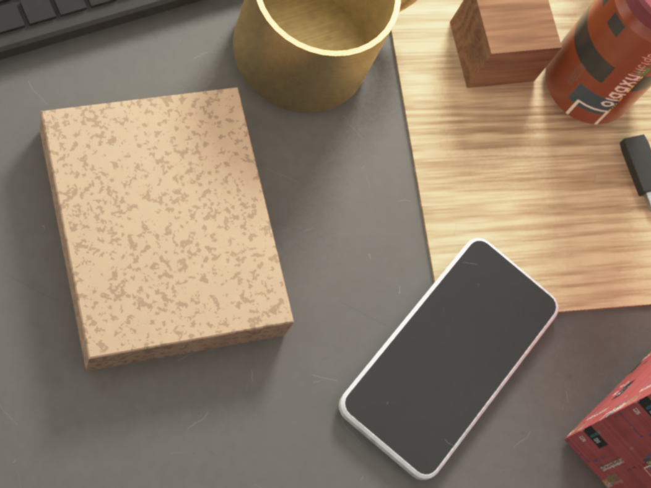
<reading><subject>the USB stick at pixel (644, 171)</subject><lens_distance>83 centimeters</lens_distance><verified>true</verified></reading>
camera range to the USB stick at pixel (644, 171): 83 centimeters.
